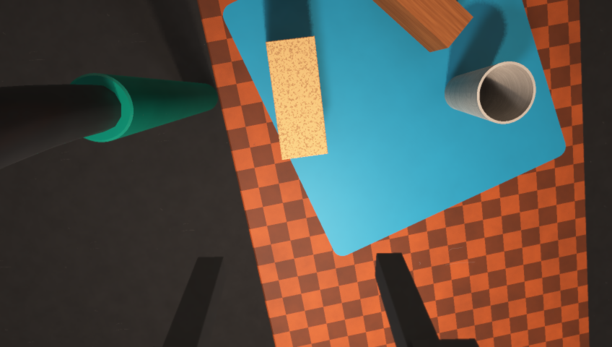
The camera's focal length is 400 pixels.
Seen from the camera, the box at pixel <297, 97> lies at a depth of 18.2 in.
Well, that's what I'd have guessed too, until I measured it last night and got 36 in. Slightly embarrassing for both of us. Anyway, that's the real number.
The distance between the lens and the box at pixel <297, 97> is 36 in.
